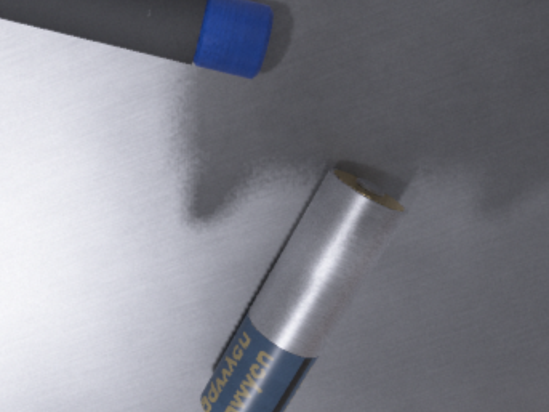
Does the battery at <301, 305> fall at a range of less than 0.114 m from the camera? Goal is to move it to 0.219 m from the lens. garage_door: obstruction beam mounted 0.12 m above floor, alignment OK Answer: No
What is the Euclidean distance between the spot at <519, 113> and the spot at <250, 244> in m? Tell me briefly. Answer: approx 0.074 m
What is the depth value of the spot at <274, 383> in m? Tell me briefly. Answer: Estimated at 0.171 m.
